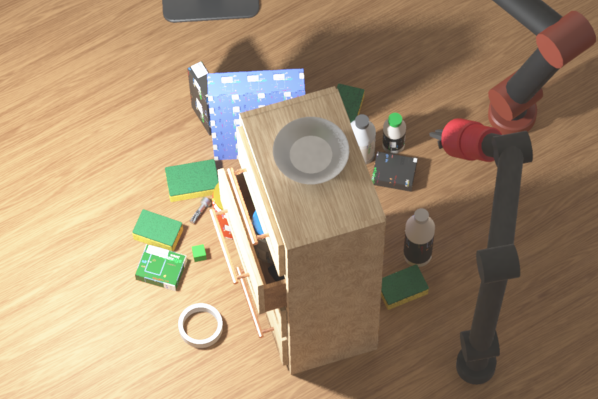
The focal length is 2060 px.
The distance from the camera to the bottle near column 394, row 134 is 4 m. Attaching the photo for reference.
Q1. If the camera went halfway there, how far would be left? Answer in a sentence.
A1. That comes to 2 m.

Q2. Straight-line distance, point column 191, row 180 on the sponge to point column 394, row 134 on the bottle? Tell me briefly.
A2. 0.4 m

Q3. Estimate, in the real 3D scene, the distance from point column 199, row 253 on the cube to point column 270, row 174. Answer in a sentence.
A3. I get 0.6 m.

